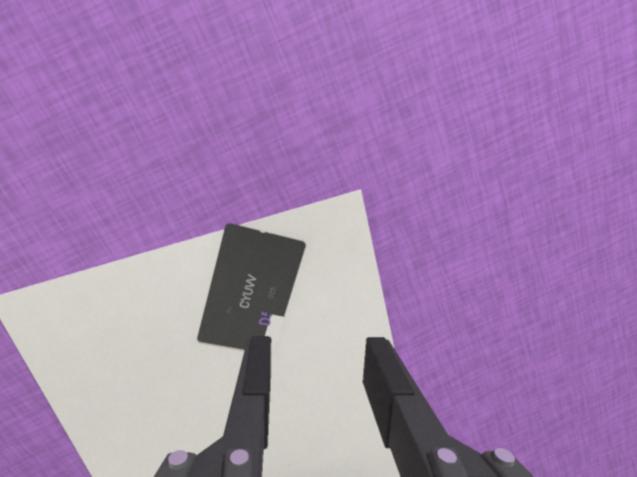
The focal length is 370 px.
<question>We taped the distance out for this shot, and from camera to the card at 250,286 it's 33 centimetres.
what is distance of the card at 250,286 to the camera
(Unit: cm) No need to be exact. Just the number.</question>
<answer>33</answer>
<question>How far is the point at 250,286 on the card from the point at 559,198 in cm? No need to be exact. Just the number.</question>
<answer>31</answer>
